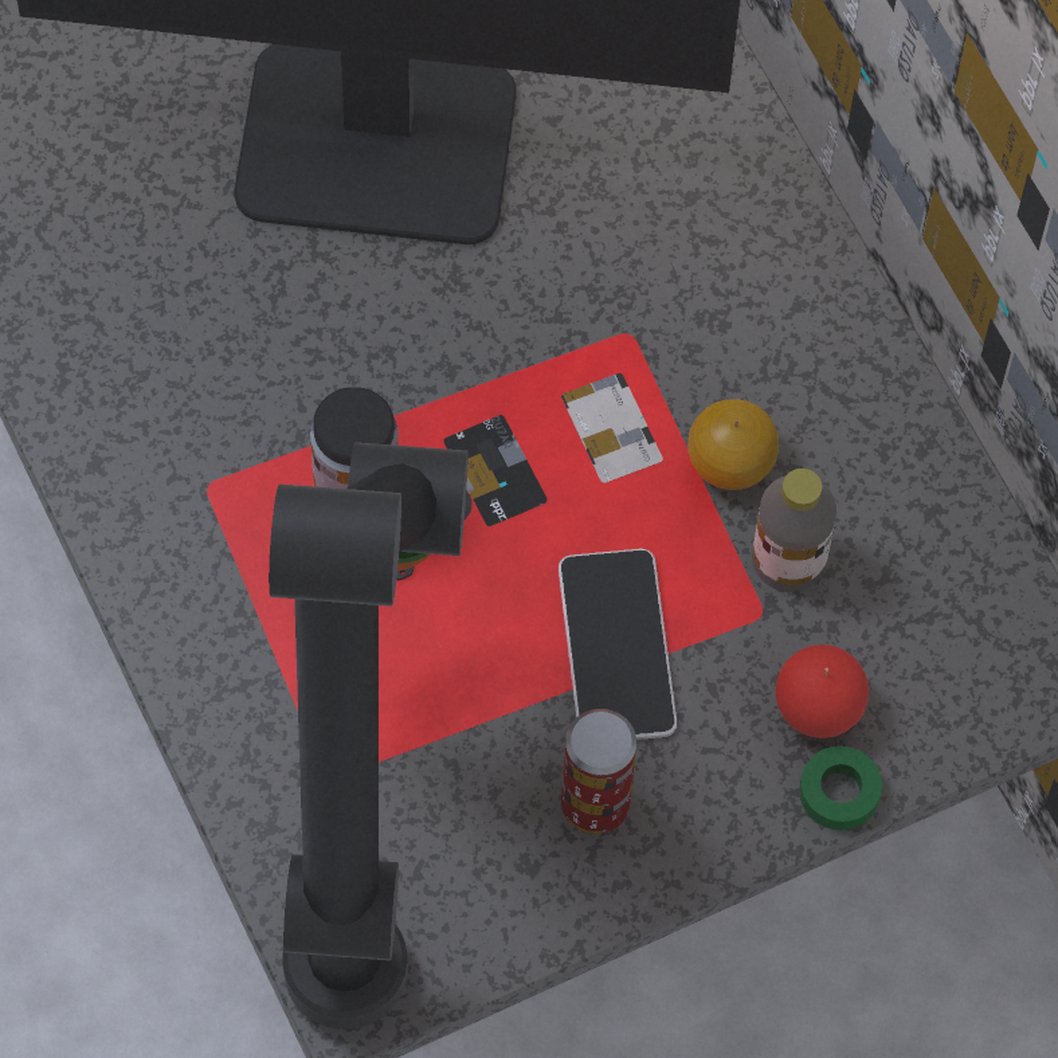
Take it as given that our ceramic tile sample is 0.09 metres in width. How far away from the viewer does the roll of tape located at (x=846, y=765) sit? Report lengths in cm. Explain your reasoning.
Actual size ≈ 6.2 cm
Edges: (800, 788), (881, 788)
Apparent size = 881 − 800 = 81 px
Focal length ≈ 4170 px
Depth = focal length × actual size / apparent size = 4170 × 6.2 / 81 = 319.2 cm
